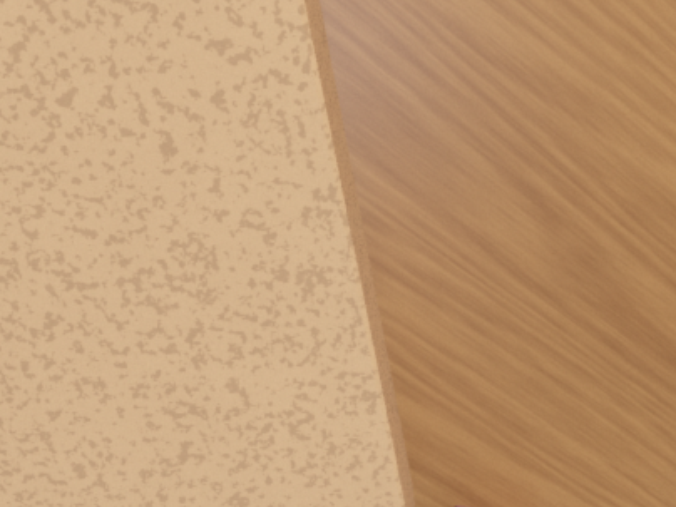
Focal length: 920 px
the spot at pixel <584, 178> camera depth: 18.9 centimetres
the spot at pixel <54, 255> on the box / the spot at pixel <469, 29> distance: 8.7 centimetres
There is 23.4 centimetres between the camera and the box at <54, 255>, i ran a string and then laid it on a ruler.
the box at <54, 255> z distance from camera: 23.4 centimetres
